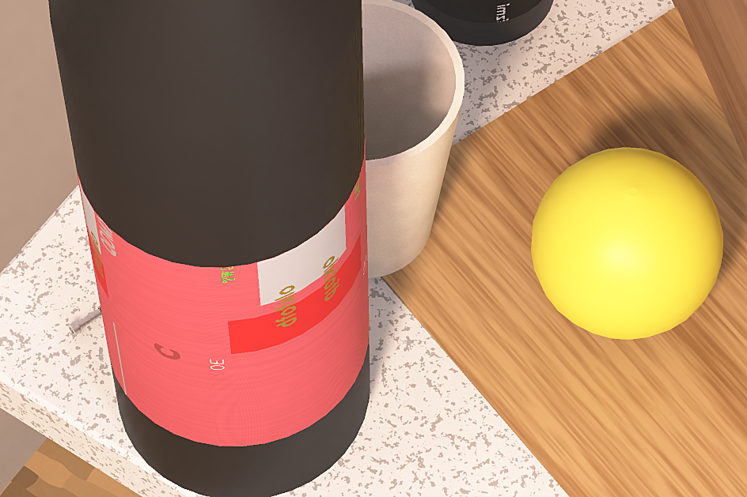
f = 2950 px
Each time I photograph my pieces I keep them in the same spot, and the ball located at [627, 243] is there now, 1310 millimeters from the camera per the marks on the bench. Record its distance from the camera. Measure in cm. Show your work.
Distance from the camera: about 131.0 cm (from the question)
No estimate is needed, so the answer is 131.0 cm.
